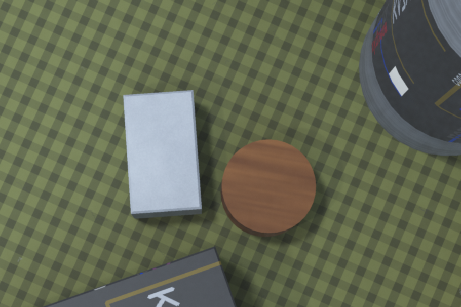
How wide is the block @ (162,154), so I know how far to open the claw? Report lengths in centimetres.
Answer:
Roughly 3.3 centimetres.
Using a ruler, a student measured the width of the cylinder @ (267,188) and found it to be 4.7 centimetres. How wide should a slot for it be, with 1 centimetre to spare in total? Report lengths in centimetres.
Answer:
Going by the figure you gave, it's 5.7 centimetres.
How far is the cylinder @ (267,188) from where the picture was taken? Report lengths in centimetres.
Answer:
Depth: 50 centimetres.
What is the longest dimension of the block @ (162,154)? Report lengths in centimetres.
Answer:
It's 5.9 centimetres long.
